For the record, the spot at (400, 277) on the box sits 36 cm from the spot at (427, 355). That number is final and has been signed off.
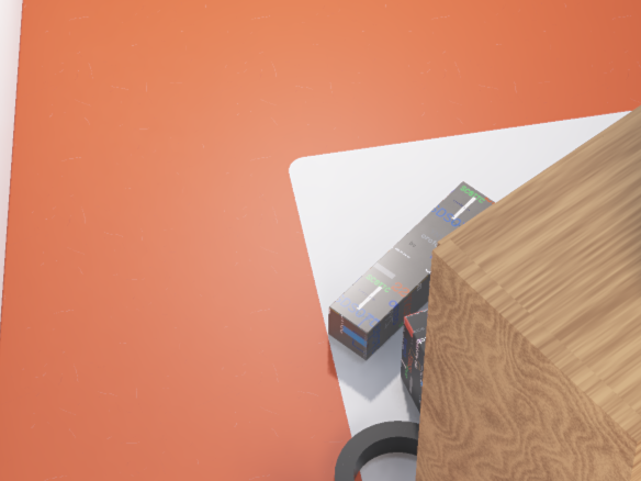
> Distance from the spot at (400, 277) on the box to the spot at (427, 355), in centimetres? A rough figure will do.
36 cm
